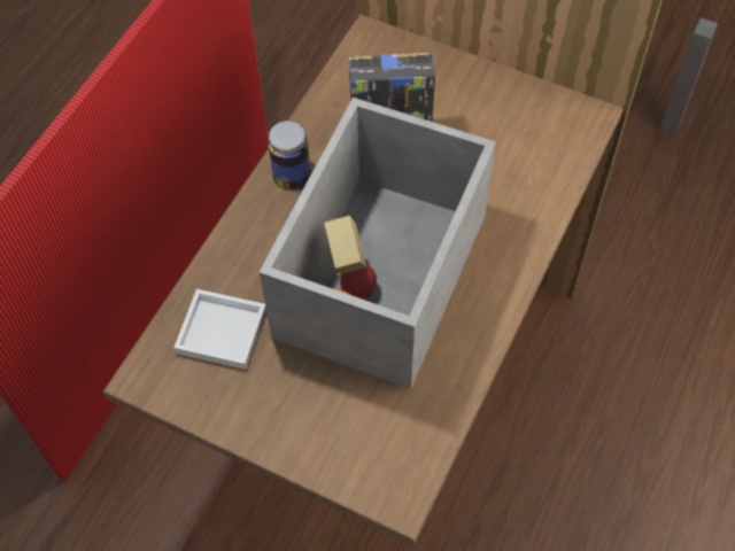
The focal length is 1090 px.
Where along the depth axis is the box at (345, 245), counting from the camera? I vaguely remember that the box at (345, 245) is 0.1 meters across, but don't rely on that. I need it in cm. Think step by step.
Physical size ≈ 5.0 cm
Endpoints: (331, 248), (360, 241)
Size in pixels = √((360 − 331)² + (248 − 241)²) = 30 px
Depth = focal length × physical size ÷ size in pixels = 1090 × 5.0 ÷ 30 = 181.7 cm
